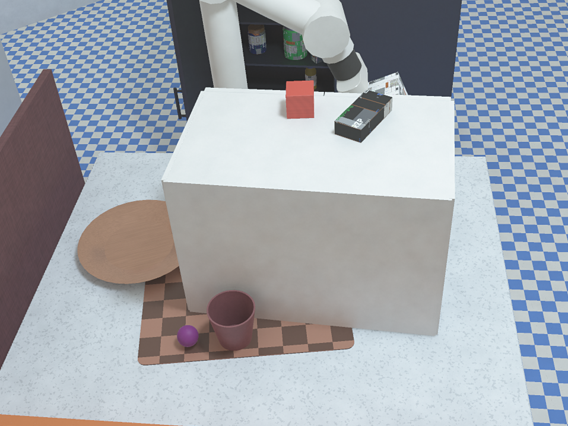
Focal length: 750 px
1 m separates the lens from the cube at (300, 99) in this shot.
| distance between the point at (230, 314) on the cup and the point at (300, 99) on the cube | 0.3 m |
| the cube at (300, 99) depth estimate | 1 m |
